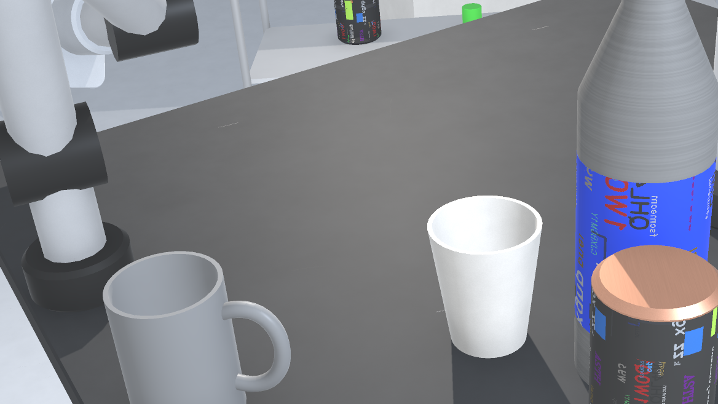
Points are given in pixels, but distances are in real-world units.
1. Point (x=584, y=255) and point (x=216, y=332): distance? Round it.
22 centimeters.
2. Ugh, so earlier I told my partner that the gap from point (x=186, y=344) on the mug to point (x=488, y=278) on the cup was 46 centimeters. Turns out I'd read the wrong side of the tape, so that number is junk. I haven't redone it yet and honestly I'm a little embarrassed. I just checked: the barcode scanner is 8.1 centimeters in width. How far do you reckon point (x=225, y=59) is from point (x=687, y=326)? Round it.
259 centimeters.
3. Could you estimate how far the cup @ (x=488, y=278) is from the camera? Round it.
63 centimeters.
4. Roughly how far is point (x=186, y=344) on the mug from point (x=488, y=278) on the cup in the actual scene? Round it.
18 centimeters.
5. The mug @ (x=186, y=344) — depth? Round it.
60 centimeters.
